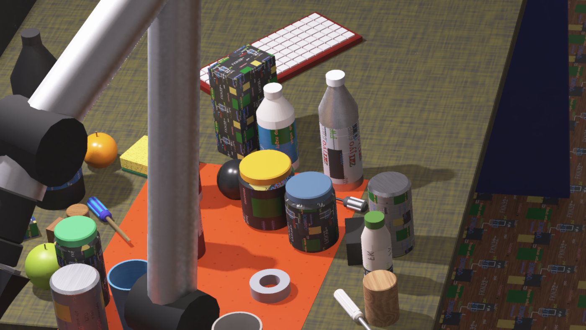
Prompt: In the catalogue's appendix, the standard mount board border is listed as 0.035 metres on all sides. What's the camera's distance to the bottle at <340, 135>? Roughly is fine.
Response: 3.4 metres

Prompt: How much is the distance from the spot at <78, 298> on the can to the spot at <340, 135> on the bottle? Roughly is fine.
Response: 0.5 metres

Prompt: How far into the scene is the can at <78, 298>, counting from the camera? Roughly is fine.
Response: 3.1 metres

